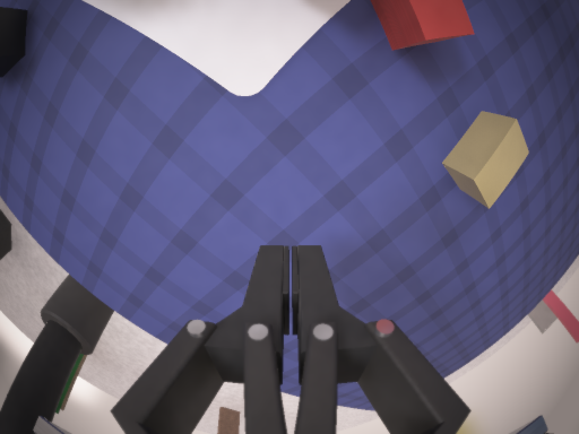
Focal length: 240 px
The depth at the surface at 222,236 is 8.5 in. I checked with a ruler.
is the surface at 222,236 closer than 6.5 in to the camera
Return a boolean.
false
